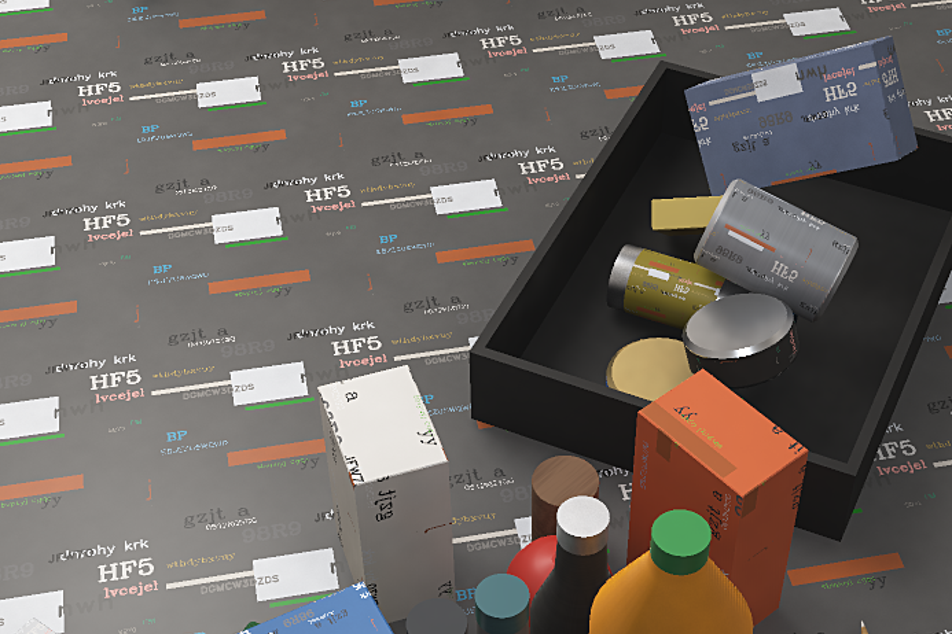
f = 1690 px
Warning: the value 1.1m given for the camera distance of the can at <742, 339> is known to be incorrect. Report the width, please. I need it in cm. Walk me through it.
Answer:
Depth ≈ 125.8 cm
Edges: (687, 354), (794, 327)
Size in pixels = √((794 - 687)² + (354 - 327)²) = 110 px
Physical size = depth · size in pixels / focal length = 125.8 · 110 / 1690 = 8.2 cm
